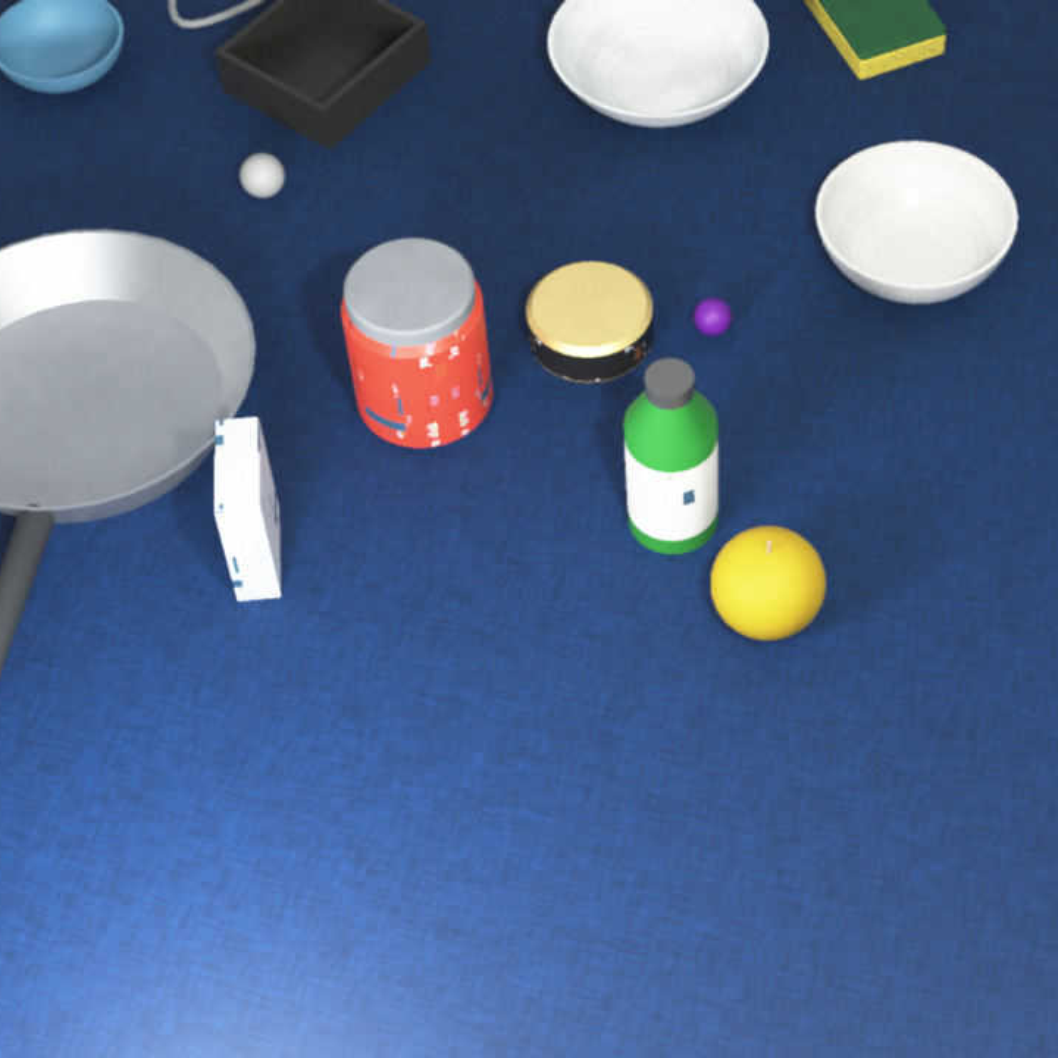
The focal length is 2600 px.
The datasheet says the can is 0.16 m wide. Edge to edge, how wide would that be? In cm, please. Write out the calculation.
True size: about 16.0 cm (as stated)
There's nothing to calculate: the width is 16.0 cm.
